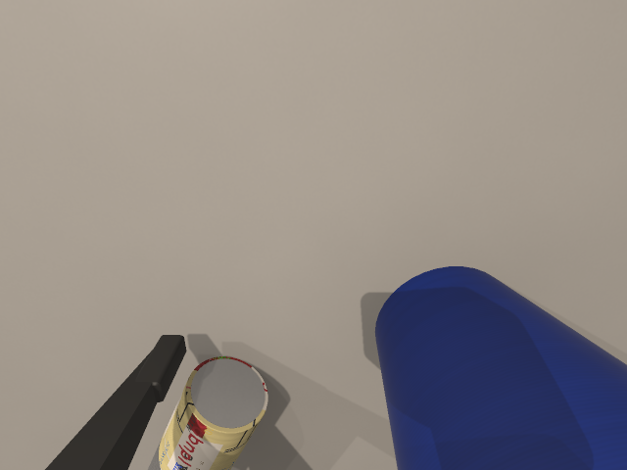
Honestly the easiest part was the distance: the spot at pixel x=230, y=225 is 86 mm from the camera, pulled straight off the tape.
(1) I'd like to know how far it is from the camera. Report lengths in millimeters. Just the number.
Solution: 86
